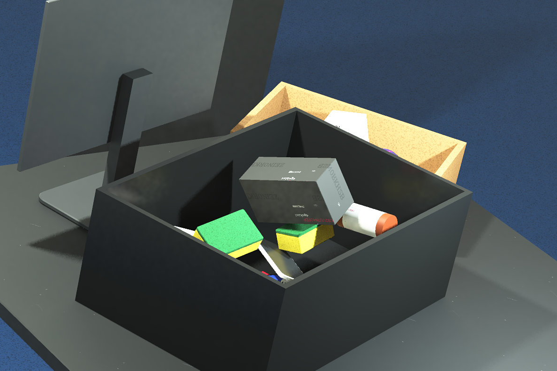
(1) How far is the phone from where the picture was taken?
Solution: 13.7 ft
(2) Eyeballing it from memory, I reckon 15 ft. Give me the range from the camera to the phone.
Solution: 13.7 ft
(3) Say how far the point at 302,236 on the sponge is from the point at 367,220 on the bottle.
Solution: 0.4 ft
